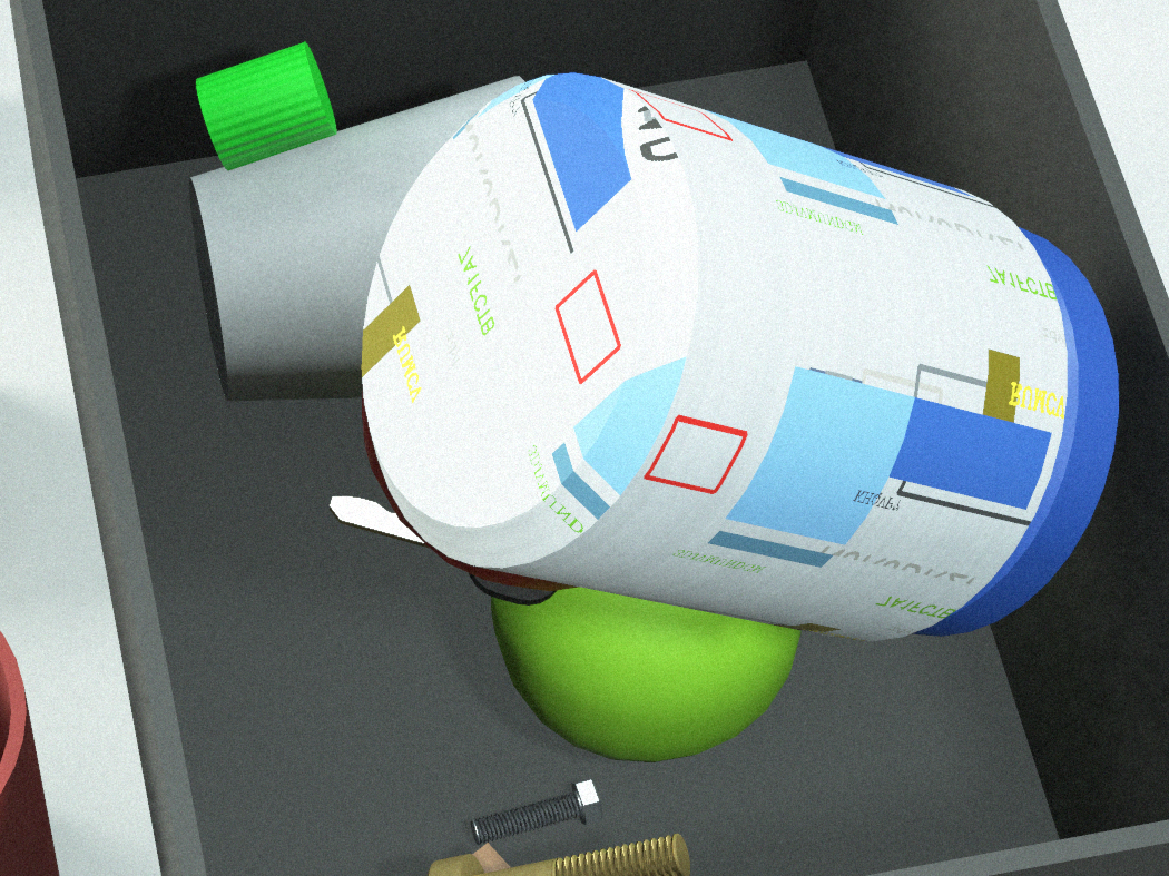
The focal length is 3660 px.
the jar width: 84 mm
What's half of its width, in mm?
42 mm.
